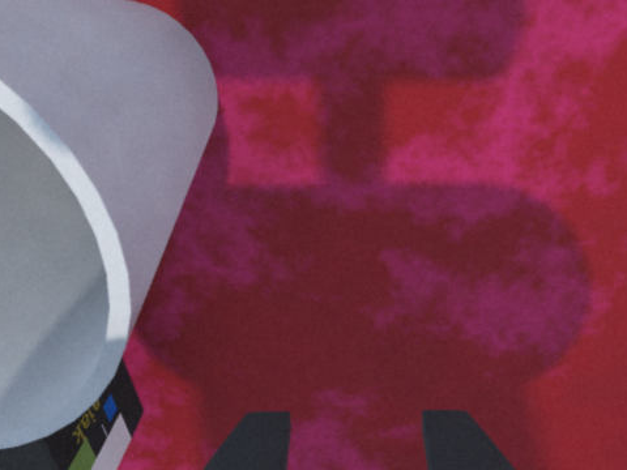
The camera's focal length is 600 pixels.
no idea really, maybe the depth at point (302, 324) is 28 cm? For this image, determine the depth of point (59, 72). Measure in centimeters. 8.8 centimetres
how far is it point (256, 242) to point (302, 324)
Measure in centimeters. 3.5 centimetres
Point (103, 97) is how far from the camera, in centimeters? 9.5 centimetres
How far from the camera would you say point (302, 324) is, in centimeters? 21.1 centimetres
